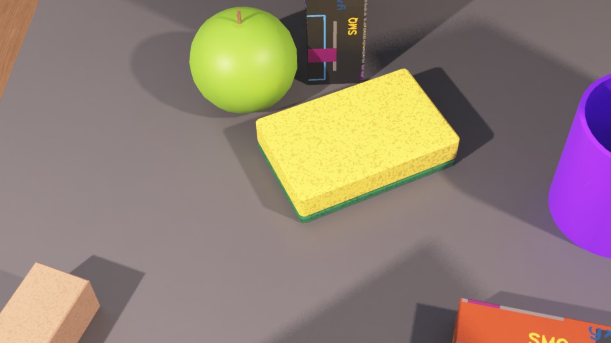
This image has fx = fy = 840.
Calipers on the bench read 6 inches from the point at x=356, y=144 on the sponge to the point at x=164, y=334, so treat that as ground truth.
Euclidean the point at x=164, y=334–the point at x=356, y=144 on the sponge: 6 inches
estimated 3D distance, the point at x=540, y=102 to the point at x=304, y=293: 8 inches
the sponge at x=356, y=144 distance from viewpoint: 19 inches
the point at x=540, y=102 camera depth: 21 inches
